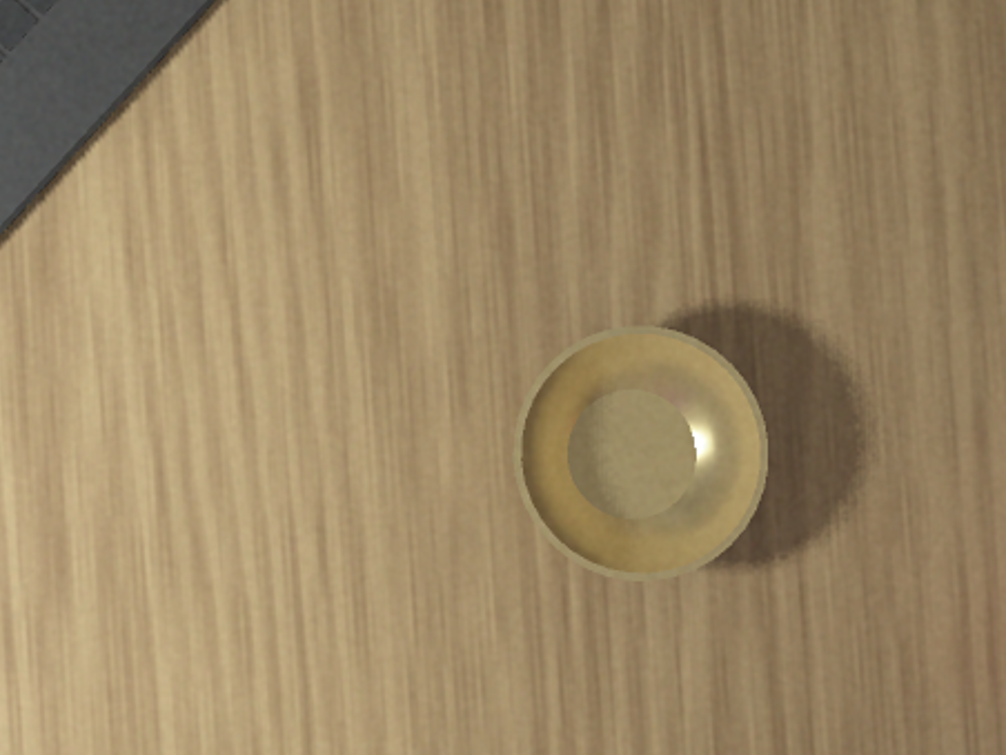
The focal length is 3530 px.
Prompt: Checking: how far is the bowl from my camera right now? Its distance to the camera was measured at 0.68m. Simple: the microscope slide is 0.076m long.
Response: 0.68m.

